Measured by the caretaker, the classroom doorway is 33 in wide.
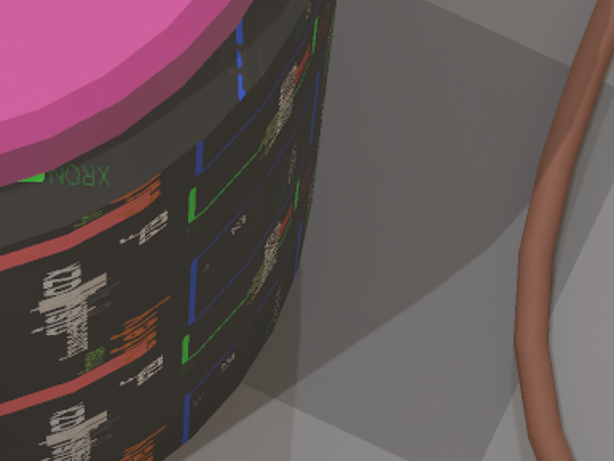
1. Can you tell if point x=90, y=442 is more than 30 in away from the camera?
No.
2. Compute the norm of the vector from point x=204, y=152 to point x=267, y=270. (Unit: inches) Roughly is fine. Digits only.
3
